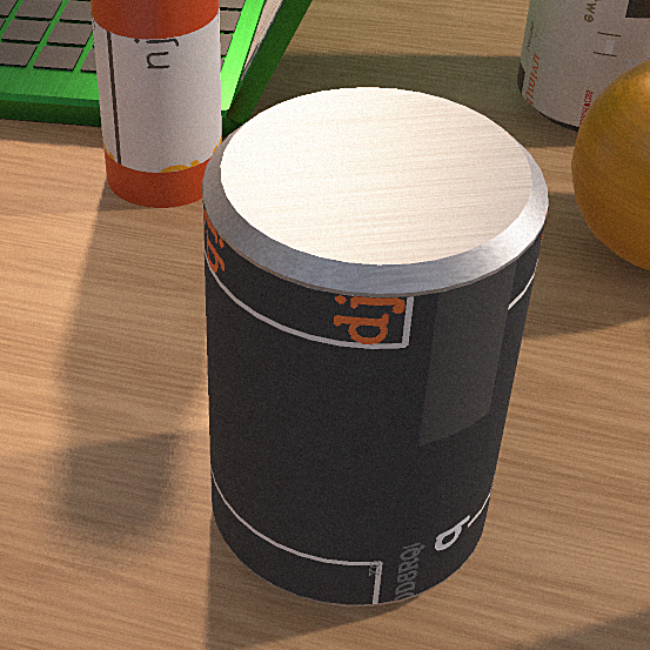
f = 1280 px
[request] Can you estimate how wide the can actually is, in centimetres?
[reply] That'd be about 7.1 cm.
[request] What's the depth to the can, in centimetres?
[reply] It's about 25.9 cm away.
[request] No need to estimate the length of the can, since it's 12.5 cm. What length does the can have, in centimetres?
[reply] 12.5 cm end to end.
